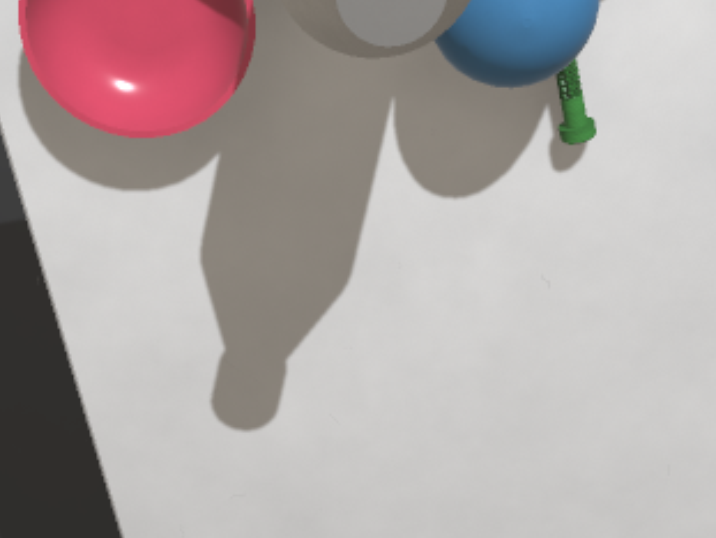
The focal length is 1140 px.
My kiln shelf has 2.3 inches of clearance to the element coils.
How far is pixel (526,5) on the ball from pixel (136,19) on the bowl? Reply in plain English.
Between pixel (526,5) on the ball and pixel (136,19) on the bowl, the distance is 6.5 inches.
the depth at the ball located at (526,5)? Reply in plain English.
The range from the camera to the ball located at (526,5) is 16.9 inches.
